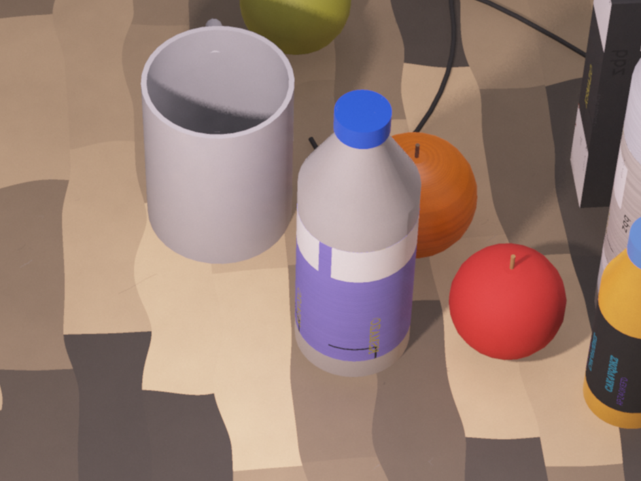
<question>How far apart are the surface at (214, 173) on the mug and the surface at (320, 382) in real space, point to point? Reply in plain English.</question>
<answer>Straight-line distance, the surface at (214, 173) on the mug to the surface at (320, 382): 0.13 metres.</answer>
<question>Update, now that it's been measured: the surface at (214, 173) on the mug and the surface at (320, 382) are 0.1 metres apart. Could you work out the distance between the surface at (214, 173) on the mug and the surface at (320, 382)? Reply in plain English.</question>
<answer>In the real scene, the surface at (214, 173) on the mug and the surface at (320, 382) are separated by 0.1 metres, point to point.</answer>
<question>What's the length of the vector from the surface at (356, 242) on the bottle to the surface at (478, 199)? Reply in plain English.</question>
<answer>In the real scene, the surface at (356, 242) on the bottle and the surface at (478, 199) are separated by 0.15 metres, point to point.</answer>
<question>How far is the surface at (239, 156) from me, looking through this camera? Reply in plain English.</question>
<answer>The camera is separated from the surface at (239, 156) by 1.07 metres.</answer>
